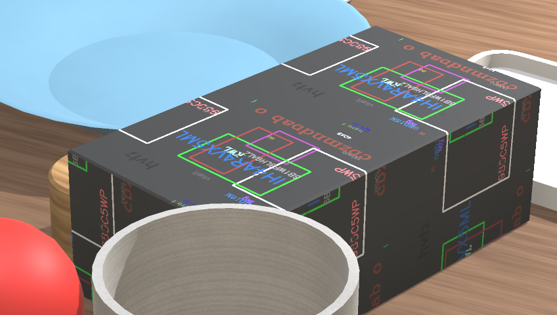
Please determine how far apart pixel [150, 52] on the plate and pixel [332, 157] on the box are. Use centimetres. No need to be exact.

24 centimeters

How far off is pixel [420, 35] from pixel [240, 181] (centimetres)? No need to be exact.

29 centimeters

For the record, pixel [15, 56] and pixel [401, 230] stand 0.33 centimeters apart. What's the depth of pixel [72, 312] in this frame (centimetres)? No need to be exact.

56 centimeters

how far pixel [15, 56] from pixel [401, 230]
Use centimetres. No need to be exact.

That 0.33 centimeters doesn't fit this picture. I'd estimate 25 centimeters.

